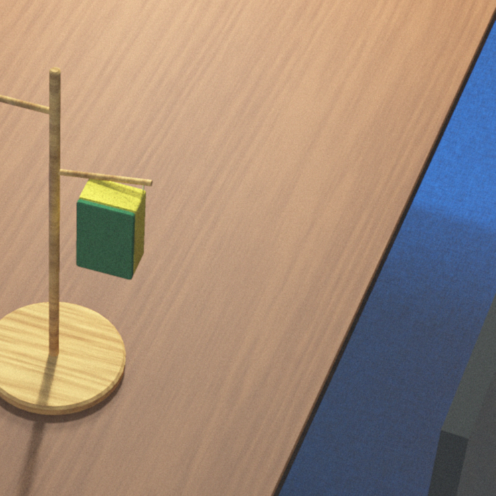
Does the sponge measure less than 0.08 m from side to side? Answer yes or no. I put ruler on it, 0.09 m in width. no
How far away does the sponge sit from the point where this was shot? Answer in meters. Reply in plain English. It's 2.84 m away.
